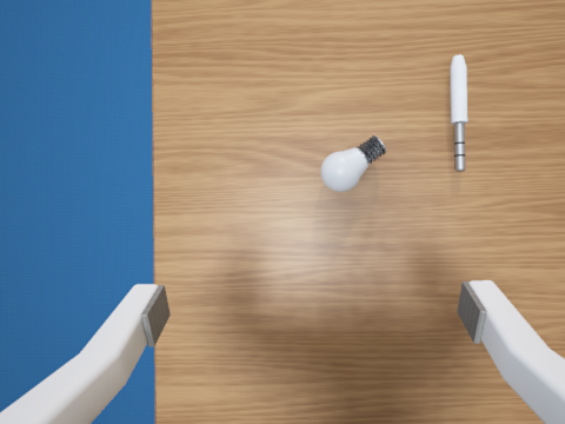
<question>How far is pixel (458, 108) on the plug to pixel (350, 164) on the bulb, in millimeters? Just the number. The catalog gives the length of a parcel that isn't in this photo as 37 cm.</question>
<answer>76</answer>
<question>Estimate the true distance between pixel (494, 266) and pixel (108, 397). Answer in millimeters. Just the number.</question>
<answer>218</answer>
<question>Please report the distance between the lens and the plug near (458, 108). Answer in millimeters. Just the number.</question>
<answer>228</answer>
